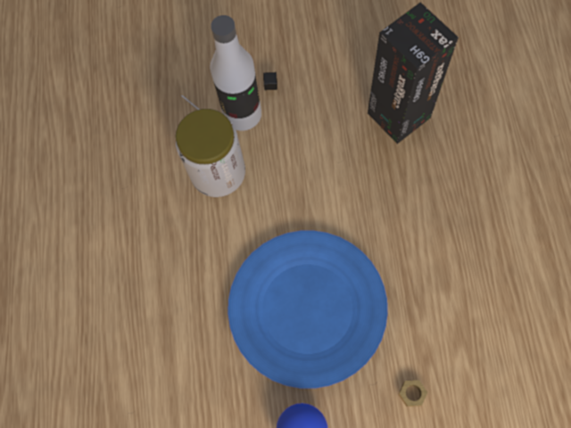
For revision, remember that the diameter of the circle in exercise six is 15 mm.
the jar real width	81 mm
